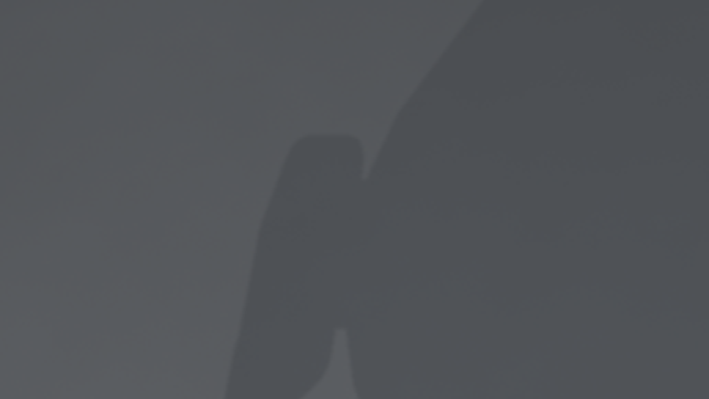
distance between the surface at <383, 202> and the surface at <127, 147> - 6.7 cm
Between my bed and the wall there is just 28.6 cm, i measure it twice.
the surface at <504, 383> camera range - 20.3 cm
